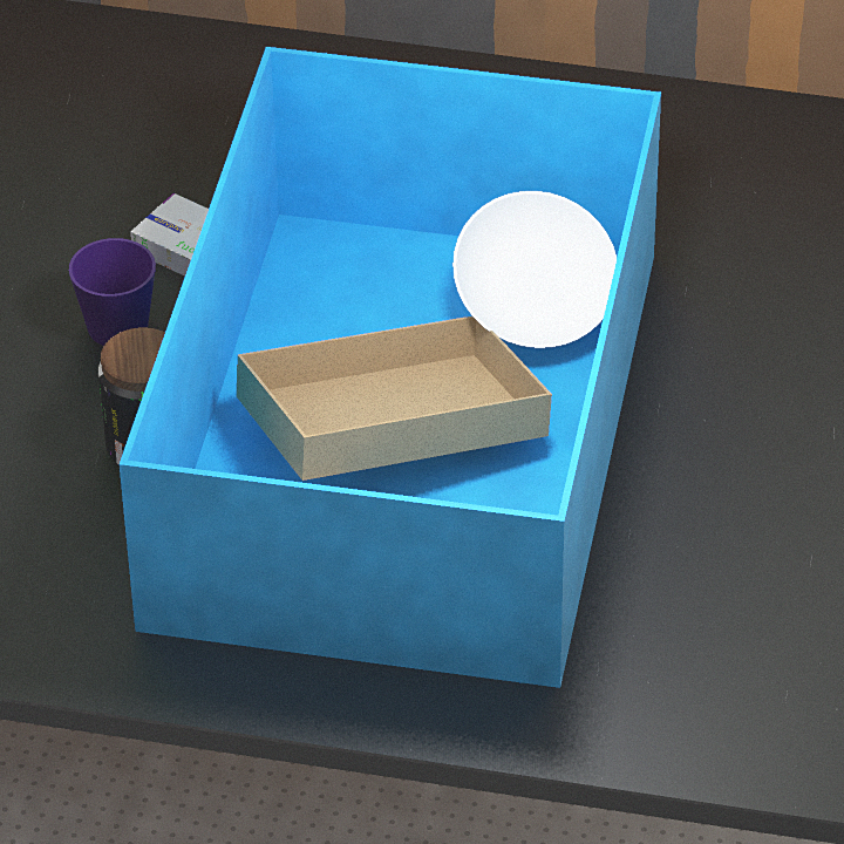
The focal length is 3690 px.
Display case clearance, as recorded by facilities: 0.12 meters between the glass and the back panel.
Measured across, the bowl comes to 0.16 meters.
